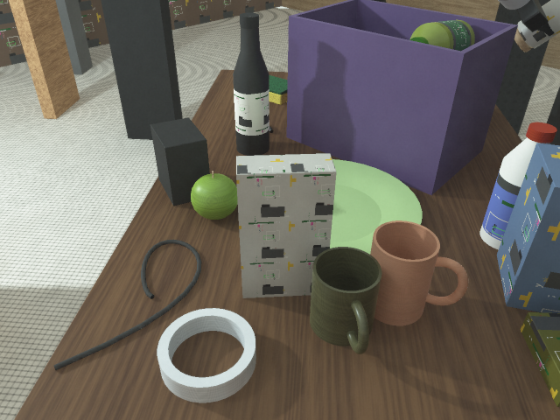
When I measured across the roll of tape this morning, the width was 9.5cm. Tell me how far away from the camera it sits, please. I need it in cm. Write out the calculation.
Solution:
Physical size ≈ 9.5 cm (your figure)
Opposite edges: (157, 355), (255, 355)
Size in pixels = 255 − 157 = 98 px
Focal length ≈ 470 px
Distance from the camera = focal length × physical size ÷ size in pixels = 470 × 9.5 ÷ 98 = 45.6 cm
